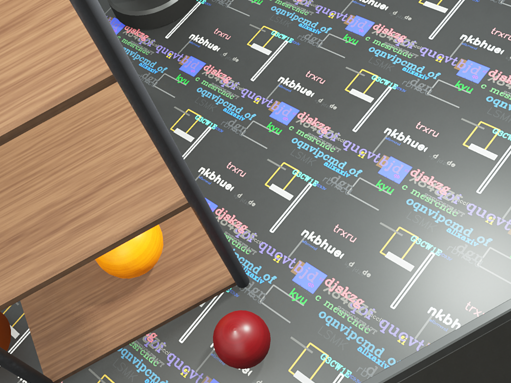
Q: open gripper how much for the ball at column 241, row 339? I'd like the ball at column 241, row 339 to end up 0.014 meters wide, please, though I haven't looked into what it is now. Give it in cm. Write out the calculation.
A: Depth ≈ 68.4 cm
Edge pixels: (213, 339), (270, 339)
Apparent size = 270 − 213 = 57 px
Focal length ≈ 710 px
True size = depth × apparent size ÷ focal length = 68.4 × 57 ÷ 710 = 5.5 cm
